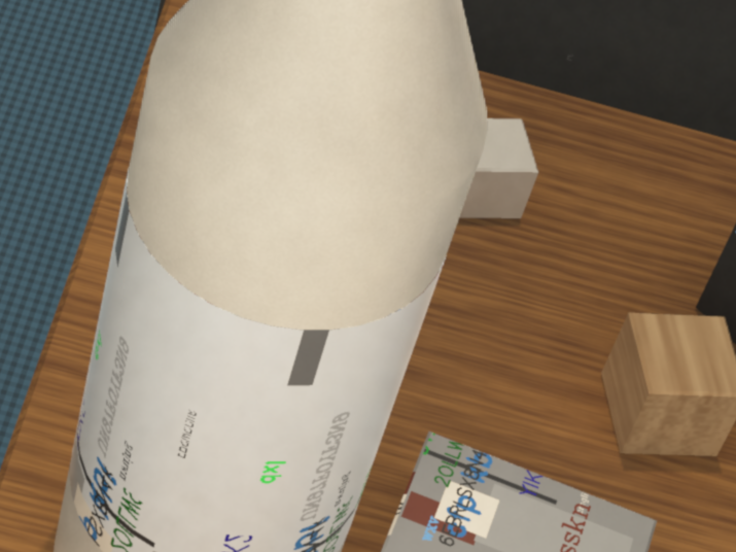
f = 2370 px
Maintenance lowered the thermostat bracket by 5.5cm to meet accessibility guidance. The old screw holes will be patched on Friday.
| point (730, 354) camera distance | 71cm. |
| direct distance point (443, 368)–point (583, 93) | 22.8cm. |
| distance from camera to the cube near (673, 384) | 69.7cm. |
